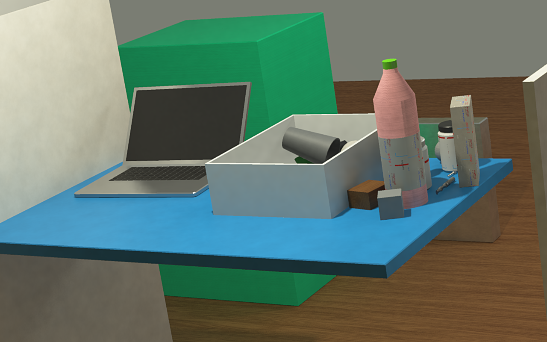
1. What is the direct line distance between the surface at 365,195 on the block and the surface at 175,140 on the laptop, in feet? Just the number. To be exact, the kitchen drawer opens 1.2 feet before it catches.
2.5
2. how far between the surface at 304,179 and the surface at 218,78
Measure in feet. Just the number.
5.9
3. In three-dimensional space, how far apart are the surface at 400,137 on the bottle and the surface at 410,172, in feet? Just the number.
0.3
